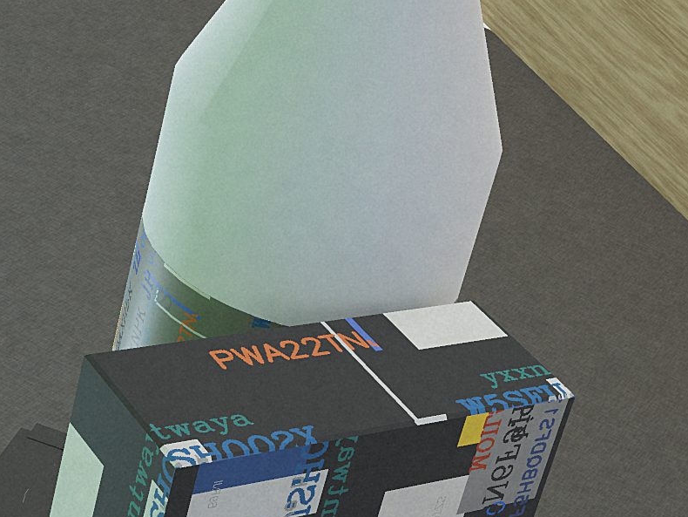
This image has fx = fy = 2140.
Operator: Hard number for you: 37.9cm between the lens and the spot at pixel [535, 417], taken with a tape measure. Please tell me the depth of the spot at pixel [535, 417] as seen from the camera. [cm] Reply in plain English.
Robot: In camera coordinates, the spot at pixel [535, 417] has a depth of 37.9cm.
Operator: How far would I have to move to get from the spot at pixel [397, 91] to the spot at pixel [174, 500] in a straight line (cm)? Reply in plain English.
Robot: The 3D distance between the spot at pixel [397, 91] and the spot at pixel [174, 500] comes to 8.8cm.
